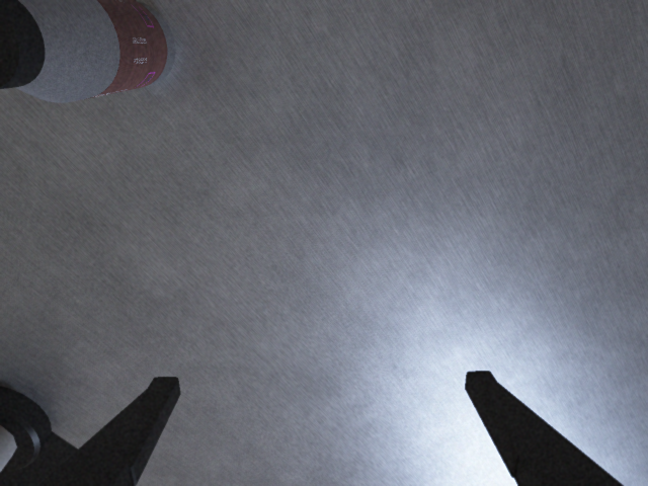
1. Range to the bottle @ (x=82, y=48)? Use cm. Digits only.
15
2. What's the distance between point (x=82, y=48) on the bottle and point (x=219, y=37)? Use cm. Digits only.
10
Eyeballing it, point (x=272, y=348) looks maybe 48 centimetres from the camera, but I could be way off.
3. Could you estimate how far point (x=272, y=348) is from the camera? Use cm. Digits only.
33
